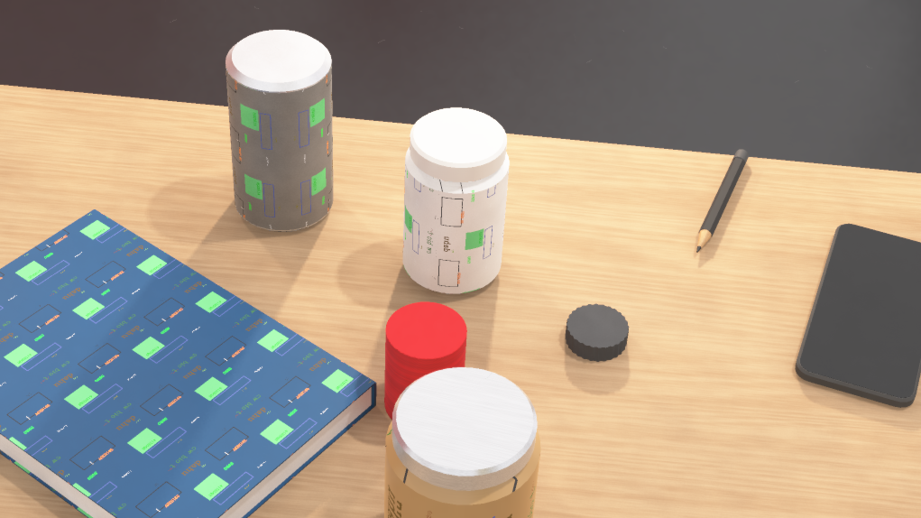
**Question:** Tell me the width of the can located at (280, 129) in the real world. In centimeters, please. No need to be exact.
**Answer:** 6

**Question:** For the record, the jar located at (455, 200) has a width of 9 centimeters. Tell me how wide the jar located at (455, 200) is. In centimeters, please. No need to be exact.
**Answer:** 9

